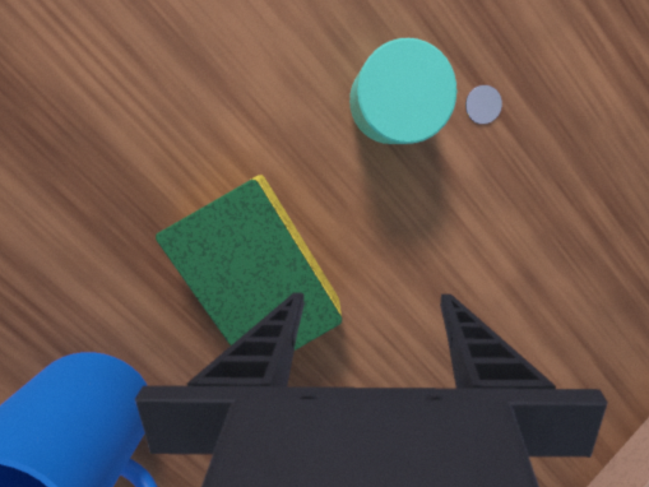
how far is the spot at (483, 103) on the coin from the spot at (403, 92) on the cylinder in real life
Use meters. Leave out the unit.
0.08
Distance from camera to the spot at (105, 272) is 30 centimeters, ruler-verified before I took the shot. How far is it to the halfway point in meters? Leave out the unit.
0.15
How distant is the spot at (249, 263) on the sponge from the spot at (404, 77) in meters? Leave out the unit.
0.124
